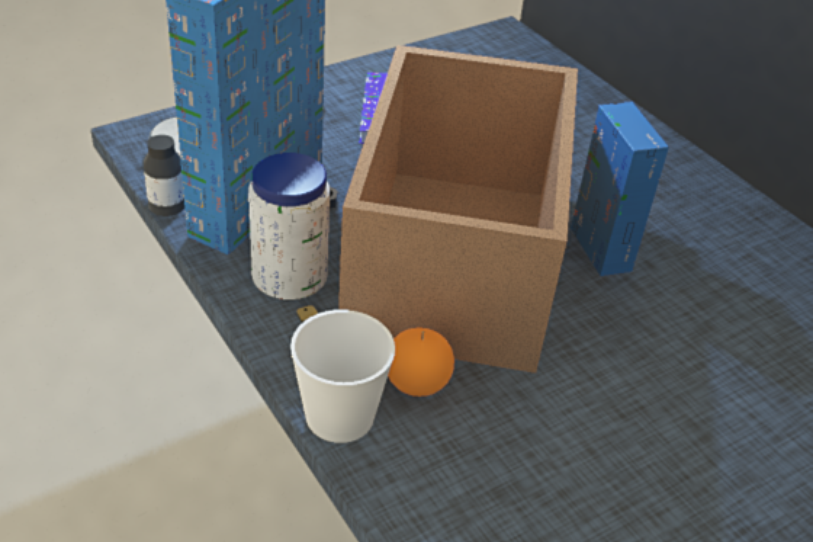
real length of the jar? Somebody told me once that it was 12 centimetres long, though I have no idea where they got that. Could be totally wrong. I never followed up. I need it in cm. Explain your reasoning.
Depth ≈ 102.7 cm
Edges: (288, 153), (288, 298)
Size in pixels = 298 − 153 = 145 px
Focal length ≈ 1010 px
Actual size = depth × size in pixels / focal length = 102.7 × 145 / 1010 = 14.7 cm
